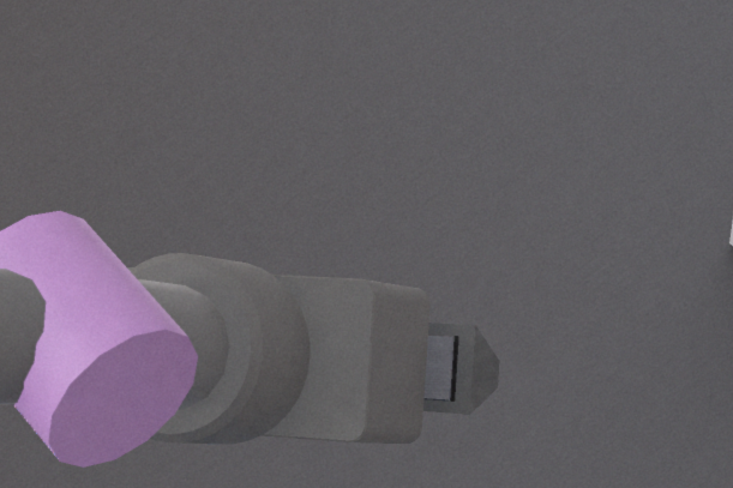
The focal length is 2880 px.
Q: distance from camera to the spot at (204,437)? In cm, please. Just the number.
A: 95
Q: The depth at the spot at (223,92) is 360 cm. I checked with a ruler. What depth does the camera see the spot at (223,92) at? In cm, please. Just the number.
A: 360
